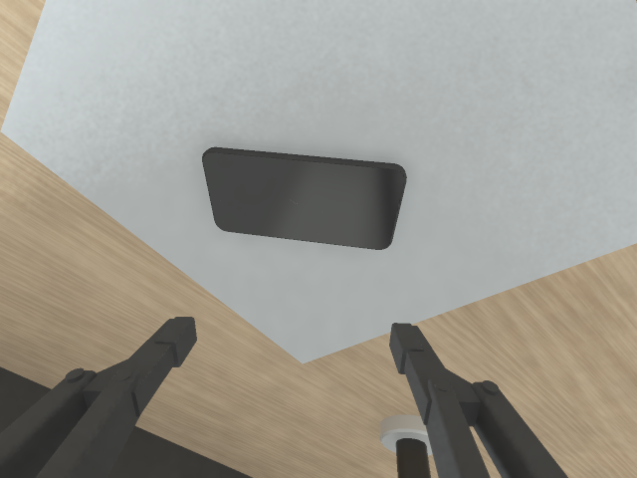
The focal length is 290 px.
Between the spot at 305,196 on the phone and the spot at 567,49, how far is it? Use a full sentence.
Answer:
Taking depth into account, the spot at 305,196 on the phone and the spot at 567,49 are 175 mm apart.
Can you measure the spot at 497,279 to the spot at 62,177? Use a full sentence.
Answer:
From the spot at 497,279 to the spot at 62,177 it is 397 mm.
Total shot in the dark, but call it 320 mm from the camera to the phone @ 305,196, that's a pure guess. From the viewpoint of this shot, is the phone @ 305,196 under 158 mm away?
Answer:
no
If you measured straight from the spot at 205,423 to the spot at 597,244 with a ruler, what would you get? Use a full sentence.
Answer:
The segment joining the spot at 205,423 and the spot at 597,244 has a length of 648 mm.
